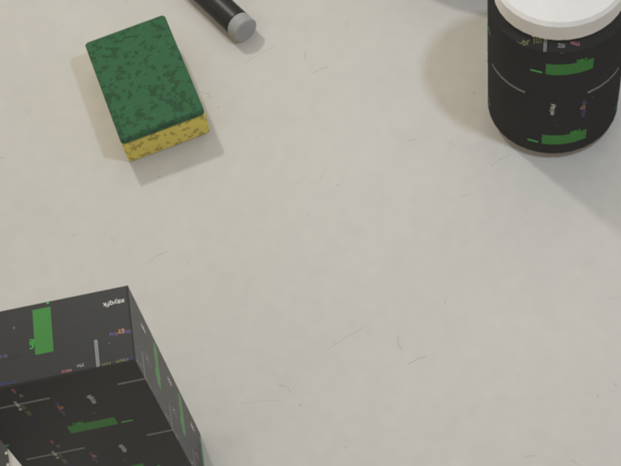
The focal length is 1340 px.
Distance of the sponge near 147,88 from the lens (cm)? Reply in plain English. 87 centimetres or so.
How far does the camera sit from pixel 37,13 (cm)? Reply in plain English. Roughly 95 centimetres from the viewpoint.
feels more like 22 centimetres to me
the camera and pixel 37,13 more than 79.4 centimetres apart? yes
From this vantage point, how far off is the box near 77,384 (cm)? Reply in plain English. I'd estimate 60.6 centimetres.
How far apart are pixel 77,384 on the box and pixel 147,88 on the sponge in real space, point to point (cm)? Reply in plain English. They're about 31 centimetres apart.
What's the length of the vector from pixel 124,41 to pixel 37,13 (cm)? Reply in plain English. roughly 9.4 centimetres
